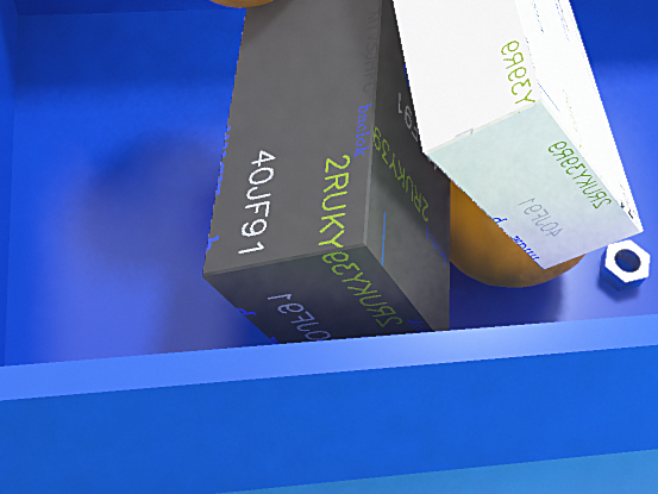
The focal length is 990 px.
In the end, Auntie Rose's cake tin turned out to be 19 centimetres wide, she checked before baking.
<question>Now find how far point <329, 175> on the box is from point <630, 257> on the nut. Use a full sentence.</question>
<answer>A string stretched from point <630, 257> on the nut to point <329, 175> on the box would measure 19 centimetres.</answer>
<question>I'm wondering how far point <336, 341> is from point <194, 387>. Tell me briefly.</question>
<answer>From point <194, 387> to point <336, 341> it is 4.4 centimetres.</answer>
